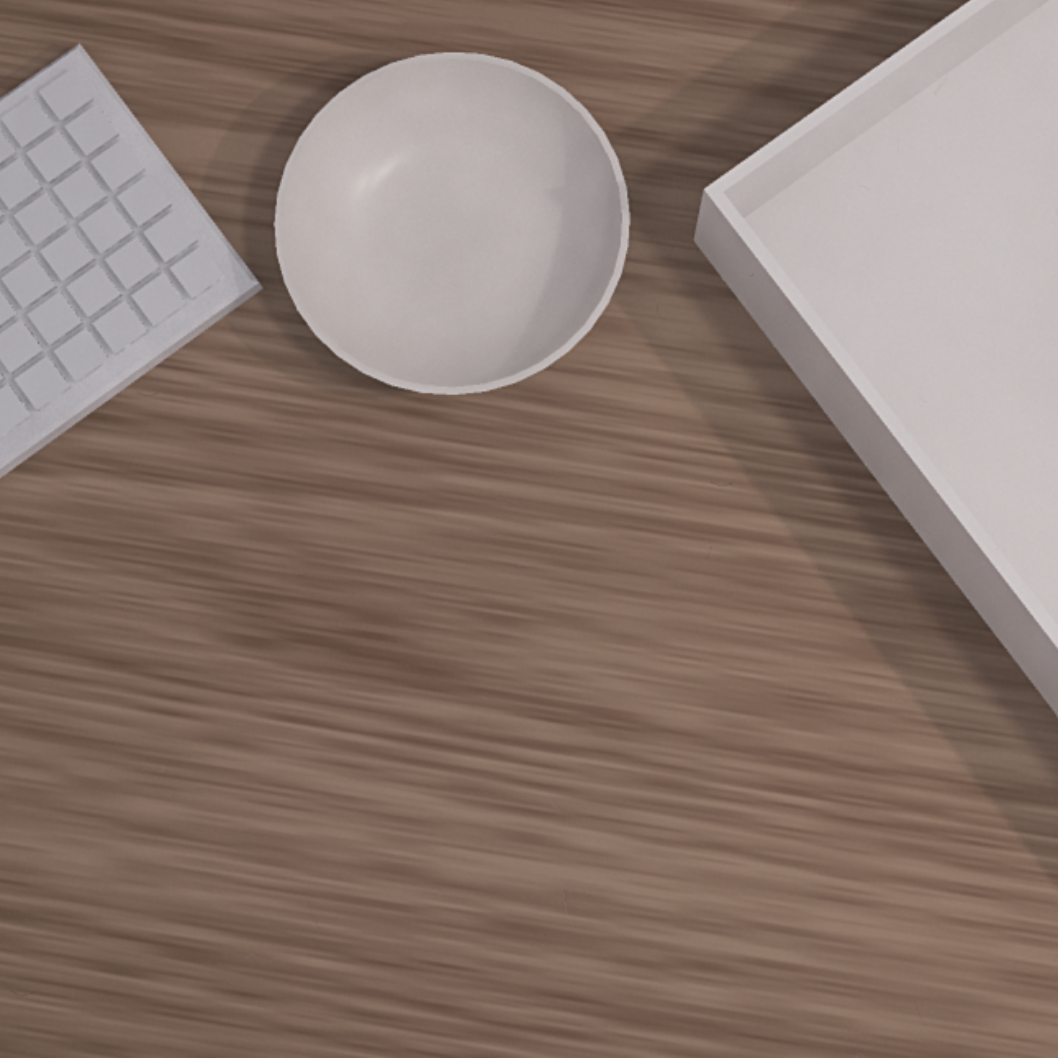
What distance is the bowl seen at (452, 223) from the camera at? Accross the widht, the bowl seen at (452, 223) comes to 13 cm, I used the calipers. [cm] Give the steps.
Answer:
True size ≈ 13.0 cm (from the question)
Edges: (328, 346), (575, 100)
Size in pixels = √((575 − 328)² + (346 − 100)²) = 349 px
Focal length ≈ 1920 px
Depth = focal length × true size / size in pixels = 1920 × 13.0 / 349 = 71.5 cm
